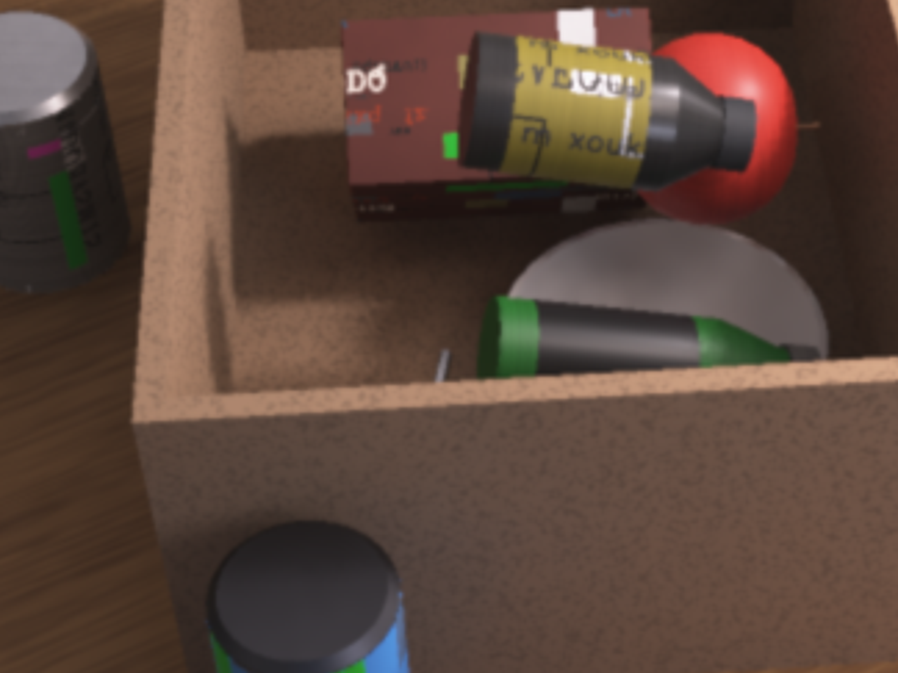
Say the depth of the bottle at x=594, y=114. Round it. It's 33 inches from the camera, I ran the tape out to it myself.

33 inches

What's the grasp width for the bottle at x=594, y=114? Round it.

2 inches

